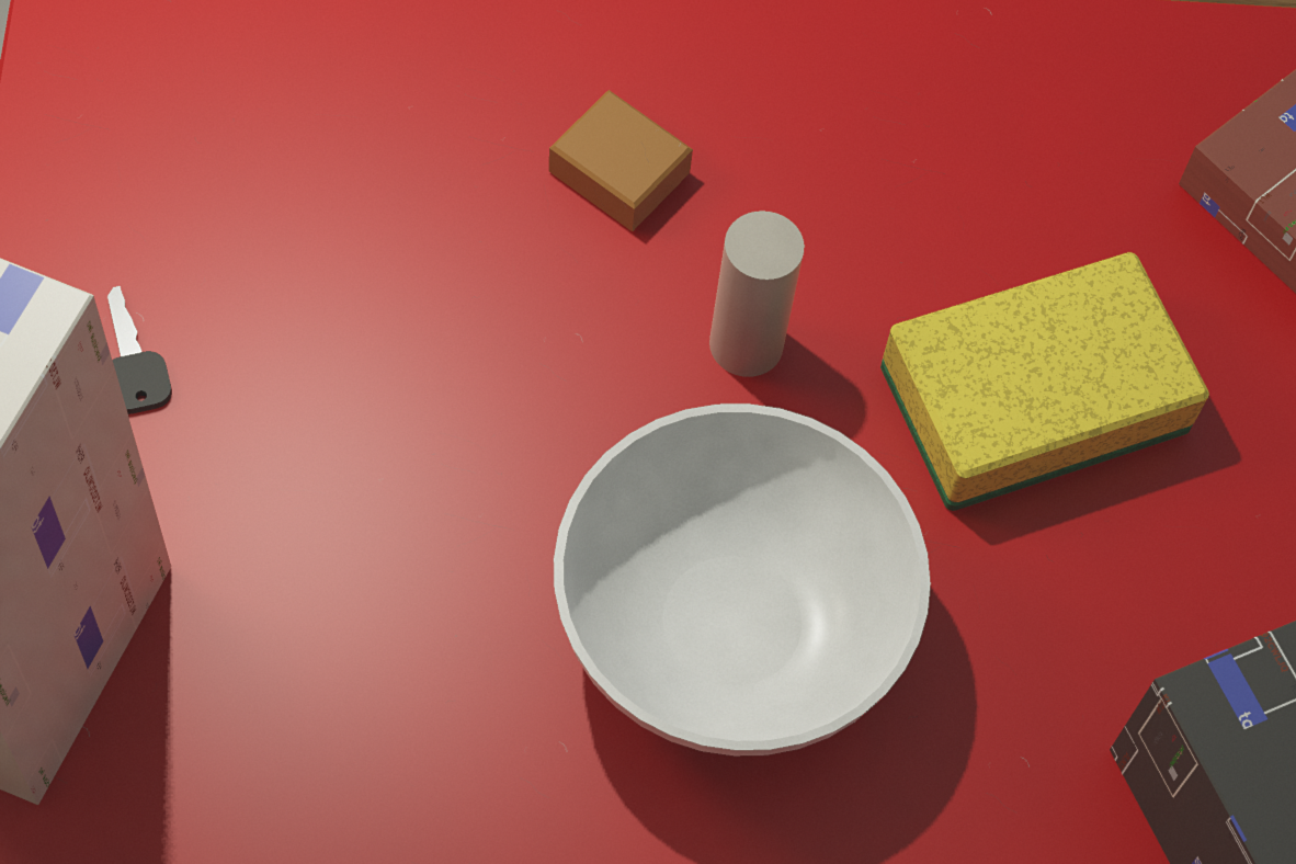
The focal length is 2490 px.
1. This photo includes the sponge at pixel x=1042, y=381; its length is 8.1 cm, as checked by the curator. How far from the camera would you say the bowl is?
The camera is 68.1 cm from the bowl.
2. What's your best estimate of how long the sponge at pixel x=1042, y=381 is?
It's 8.1 cm long.
